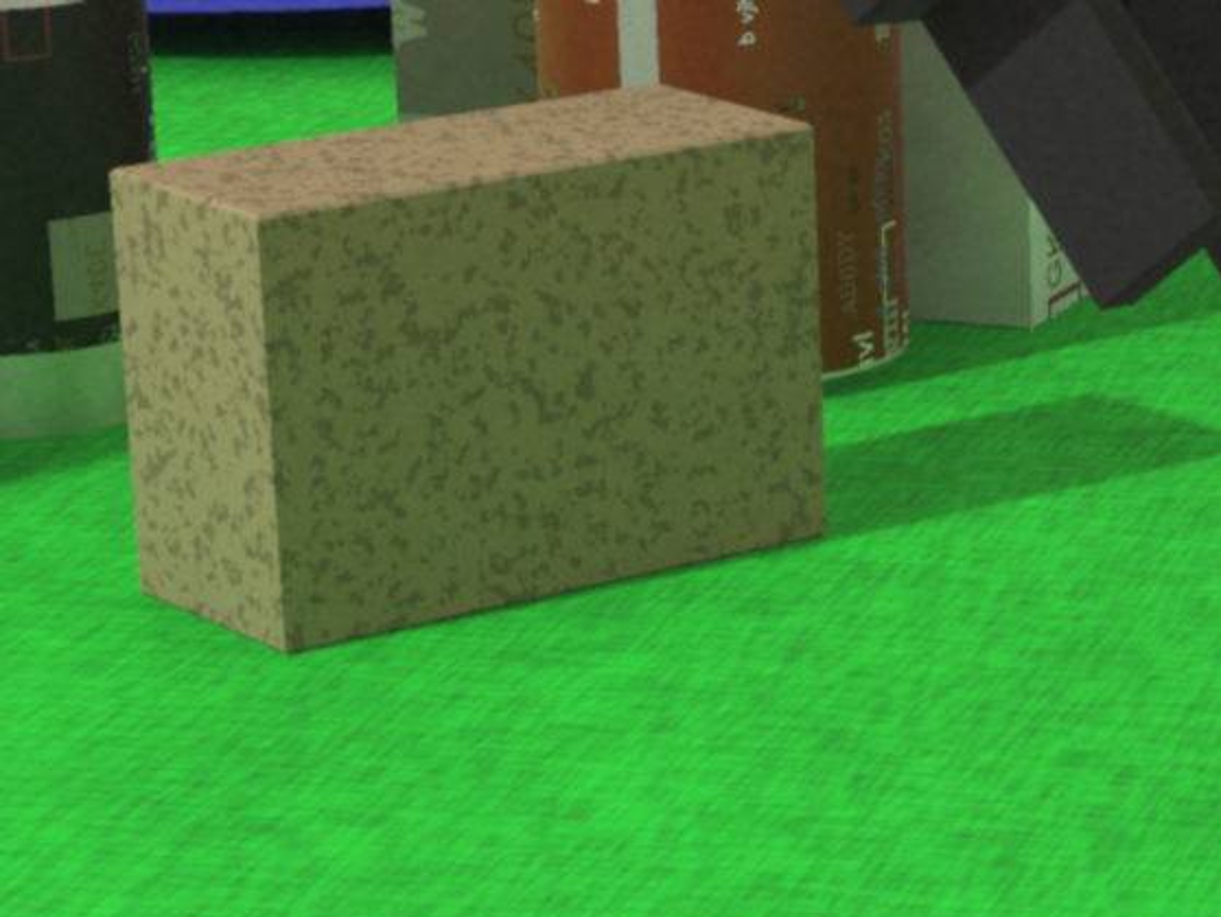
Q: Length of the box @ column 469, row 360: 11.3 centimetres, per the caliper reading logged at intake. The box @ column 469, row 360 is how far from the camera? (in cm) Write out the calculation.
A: True size ≈ 11.3 cm (your figure)
Endpoints: (130, 422), (819, 313)
Apparent size = √((819 − 130)² + (422 − 313)²) = 698 px
Focal length ≈ 5760 px
Depth = focal length × true size / apparent size = 5760 × 11.3 / 698 = 93.2 cm
